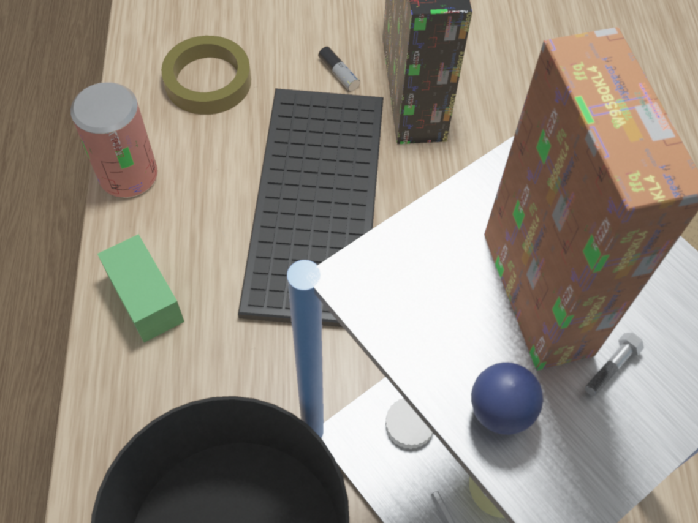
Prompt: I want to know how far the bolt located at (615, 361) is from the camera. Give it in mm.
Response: 483 millimetres.

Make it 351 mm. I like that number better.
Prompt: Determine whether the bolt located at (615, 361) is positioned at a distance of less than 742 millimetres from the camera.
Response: Yes.

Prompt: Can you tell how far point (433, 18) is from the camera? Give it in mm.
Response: 802 millimetres.

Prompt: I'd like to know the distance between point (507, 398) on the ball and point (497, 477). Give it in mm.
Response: 50 millimetres.

